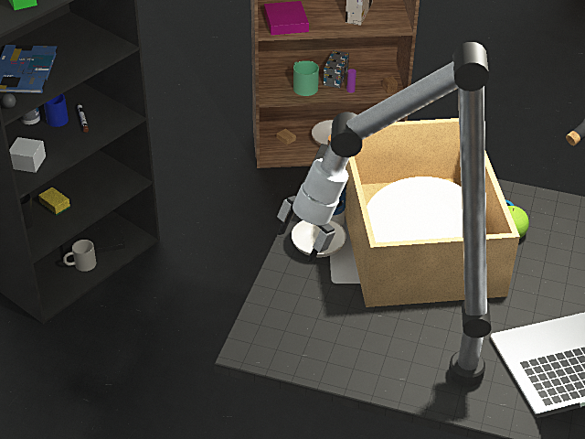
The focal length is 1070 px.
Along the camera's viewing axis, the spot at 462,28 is 4.7 metres out.
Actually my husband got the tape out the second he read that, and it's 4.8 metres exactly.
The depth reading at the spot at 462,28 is 4.8 metres.
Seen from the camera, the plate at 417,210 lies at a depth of 2.4 metres.
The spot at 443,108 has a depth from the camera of 4.3 metres.
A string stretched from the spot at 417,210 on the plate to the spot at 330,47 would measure 1.8 metres.
